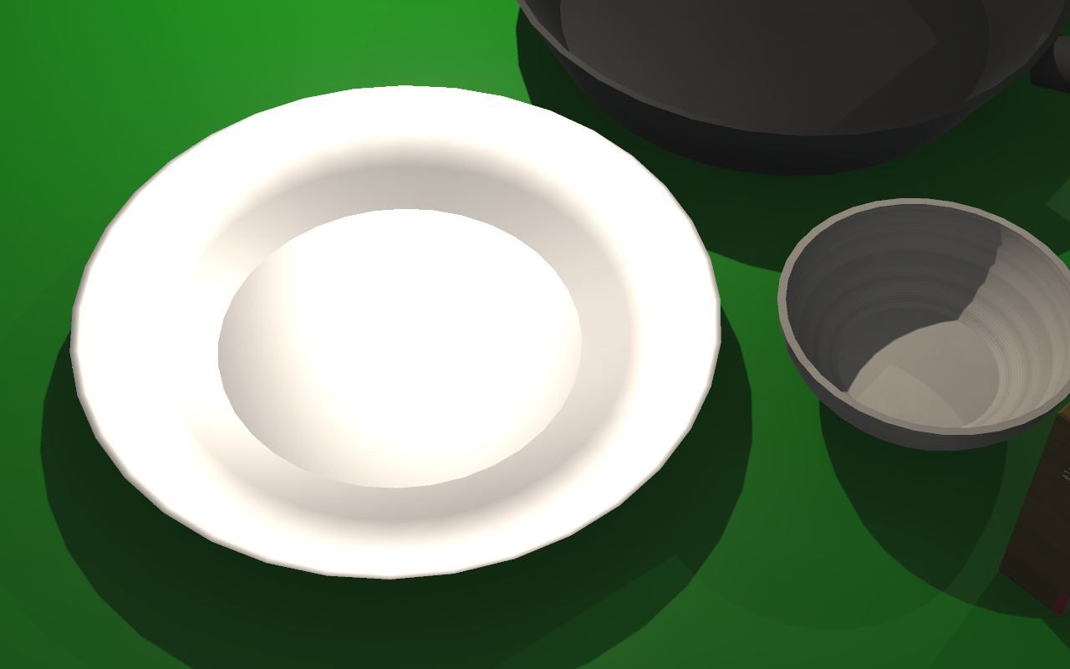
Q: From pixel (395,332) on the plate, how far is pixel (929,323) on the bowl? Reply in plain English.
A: Roughly 0.198 metres.
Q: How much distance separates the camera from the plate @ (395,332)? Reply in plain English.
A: About 0.674 metres.
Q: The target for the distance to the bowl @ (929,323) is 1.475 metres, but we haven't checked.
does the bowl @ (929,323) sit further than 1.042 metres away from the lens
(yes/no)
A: No.
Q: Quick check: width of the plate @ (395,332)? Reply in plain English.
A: Roughly 0.231 metres.
